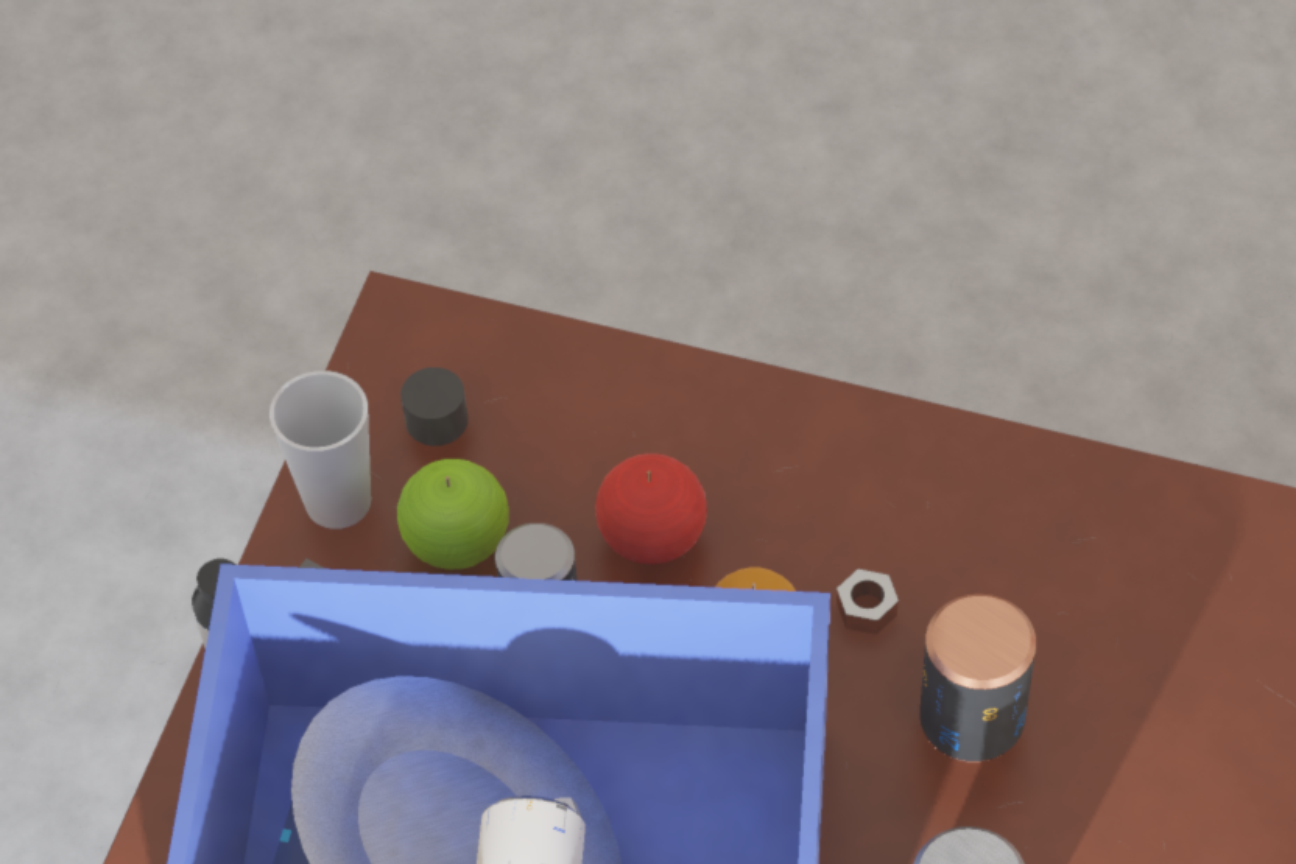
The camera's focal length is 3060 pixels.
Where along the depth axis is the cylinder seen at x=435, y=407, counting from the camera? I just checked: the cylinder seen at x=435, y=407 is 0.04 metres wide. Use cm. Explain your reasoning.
Physical size ≈ 4.0 cm (your figure)
Edges: (404, 411), (464, 401)
Size in the image = √((464 - 404)² + (411 - 401)²) = 61 px
Distance from the camera = focal length · physical size / size in the image = 3060 · 4.0 / 61 = 200.7 cm
